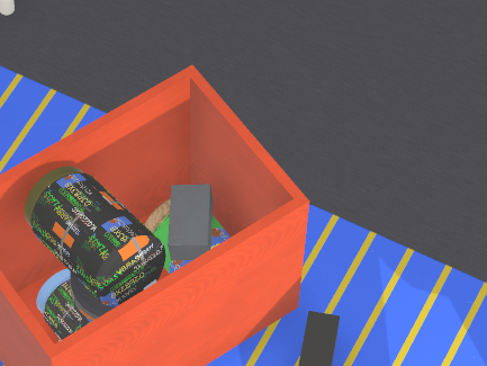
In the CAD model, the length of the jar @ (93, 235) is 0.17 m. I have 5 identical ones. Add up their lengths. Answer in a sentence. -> That would be 0.85 m.
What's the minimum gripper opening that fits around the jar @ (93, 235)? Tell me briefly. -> 0.09 m wide.
